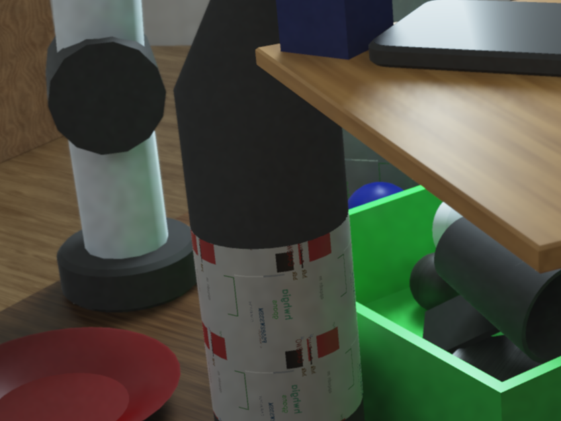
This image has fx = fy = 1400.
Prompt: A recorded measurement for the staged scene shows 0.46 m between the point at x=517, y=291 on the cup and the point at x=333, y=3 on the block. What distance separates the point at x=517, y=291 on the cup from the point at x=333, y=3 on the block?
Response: 0.46 m.

